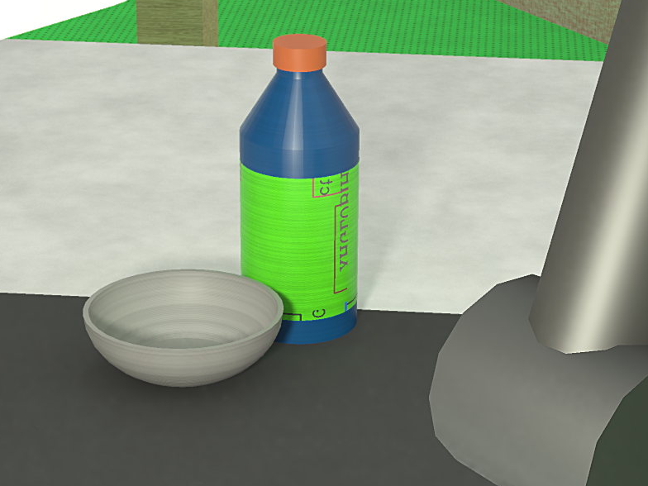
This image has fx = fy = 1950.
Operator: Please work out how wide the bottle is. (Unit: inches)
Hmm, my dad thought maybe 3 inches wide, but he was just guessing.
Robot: 2.6 inches
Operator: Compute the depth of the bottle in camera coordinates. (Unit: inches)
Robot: 43 inches
